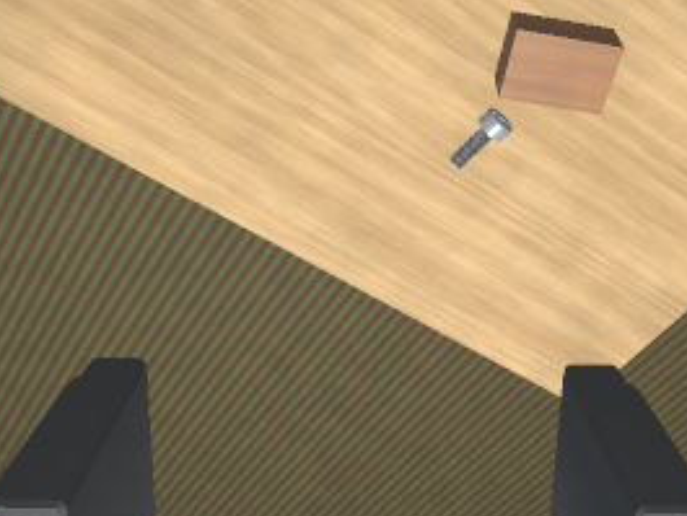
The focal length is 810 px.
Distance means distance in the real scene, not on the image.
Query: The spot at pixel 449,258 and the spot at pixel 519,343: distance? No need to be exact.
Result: 7 cm
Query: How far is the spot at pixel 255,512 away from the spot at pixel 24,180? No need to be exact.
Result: 99 cm
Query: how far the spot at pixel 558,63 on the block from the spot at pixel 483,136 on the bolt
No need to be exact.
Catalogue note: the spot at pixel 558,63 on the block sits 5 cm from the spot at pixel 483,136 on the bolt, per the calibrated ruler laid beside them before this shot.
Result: 5 cm
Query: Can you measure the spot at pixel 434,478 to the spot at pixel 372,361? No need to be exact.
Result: 37 cm
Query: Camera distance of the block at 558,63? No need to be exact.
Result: 33 cm
